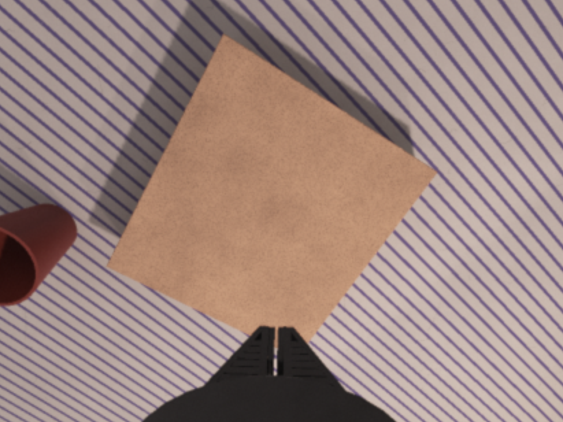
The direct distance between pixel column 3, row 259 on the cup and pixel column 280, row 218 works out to 278 millimetres.
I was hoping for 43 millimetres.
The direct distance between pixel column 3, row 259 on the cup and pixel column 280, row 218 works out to 278 millimetres.
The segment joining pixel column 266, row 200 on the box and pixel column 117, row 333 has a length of 269 millimetres.
